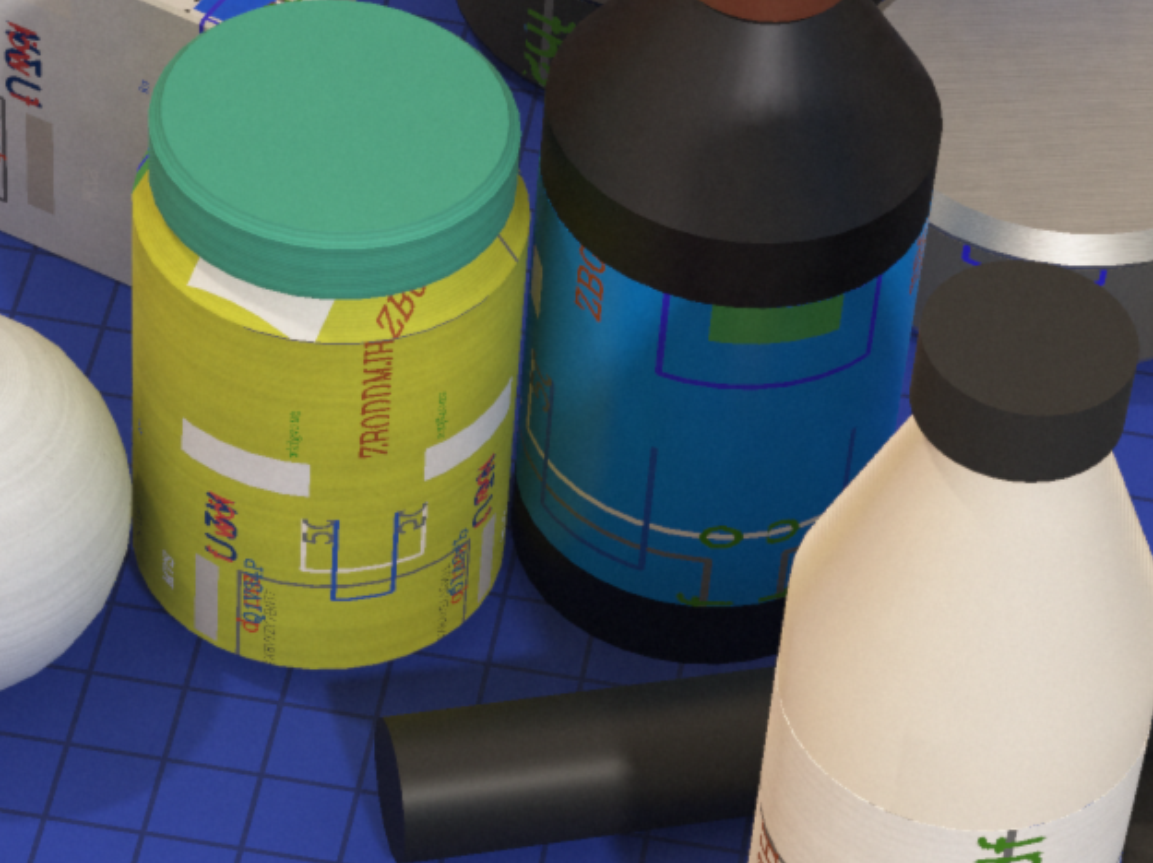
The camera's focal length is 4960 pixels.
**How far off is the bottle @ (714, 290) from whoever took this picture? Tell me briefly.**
Estimated at 79.6 cm.

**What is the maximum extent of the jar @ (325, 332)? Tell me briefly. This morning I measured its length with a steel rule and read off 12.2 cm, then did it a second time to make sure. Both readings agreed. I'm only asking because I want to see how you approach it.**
12.2 cm.

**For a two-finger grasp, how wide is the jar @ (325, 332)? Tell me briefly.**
6.7 cm wide.

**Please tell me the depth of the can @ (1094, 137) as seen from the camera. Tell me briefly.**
Depth: 98.4 cm.

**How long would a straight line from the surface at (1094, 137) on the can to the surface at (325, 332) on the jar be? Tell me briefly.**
19.9 cm

